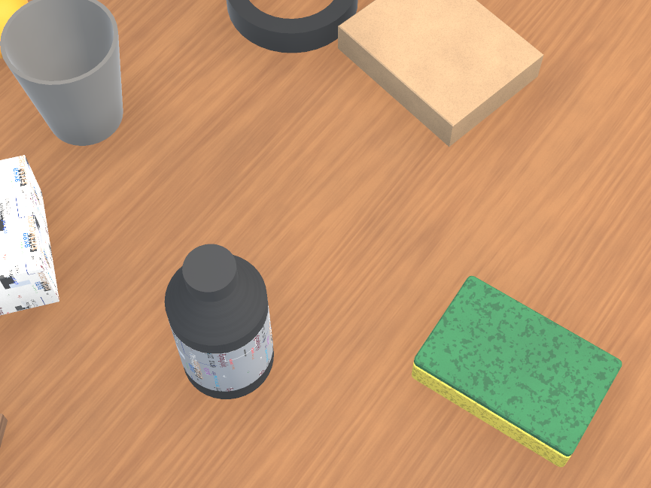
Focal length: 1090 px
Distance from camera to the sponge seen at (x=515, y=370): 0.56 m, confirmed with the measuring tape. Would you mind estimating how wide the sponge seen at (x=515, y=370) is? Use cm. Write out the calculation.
Distance from the camera ~ 56.0 cm (your figure)
Endpoints: (484, 421), (544, 316)
Size in pixels = sqrt((544 - 484)**2 + (421 - 316)**2) = 121 px
Actual size = distance from the camera * size in pixels / focal length = 56.0 * 121 / 1090 = 6.2 cm
